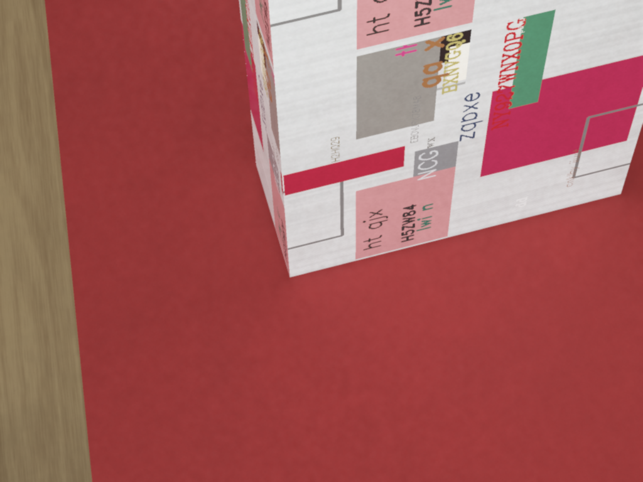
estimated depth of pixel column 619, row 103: 36.2 centimetres
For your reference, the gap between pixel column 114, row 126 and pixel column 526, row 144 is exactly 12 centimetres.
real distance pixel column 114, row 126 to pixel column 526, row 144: 12 centimetres
